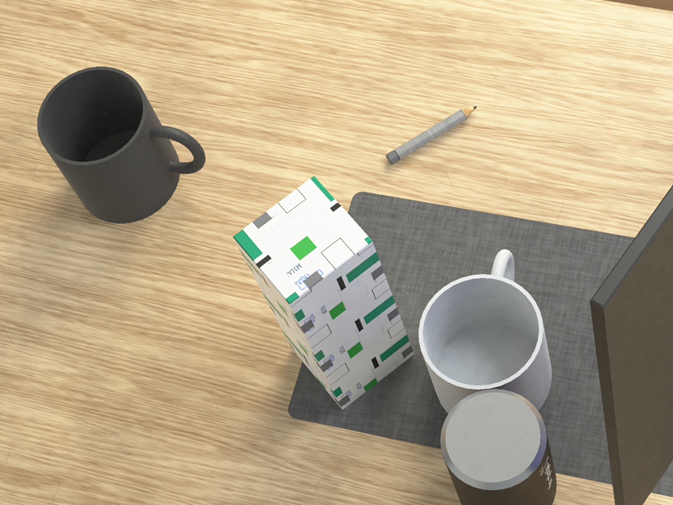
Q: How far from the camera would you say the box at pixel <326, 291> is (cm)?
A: about 117.9 centimetres
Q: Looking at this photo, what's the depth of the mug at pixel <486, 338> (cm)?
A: about 133.8 centimetres
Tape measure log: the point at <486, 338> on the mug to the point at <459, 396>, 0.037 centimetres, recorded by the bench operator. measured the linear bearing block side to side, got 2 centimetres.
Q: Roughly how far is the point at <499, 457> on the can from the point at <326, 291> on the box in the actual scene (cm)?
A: about 16.5 centimetres
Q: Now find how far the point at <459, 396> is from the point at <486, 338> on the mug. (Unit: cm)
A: I think there's been a mix-up: it looks like 9.7 centimetres, not 0.037 centimetres.
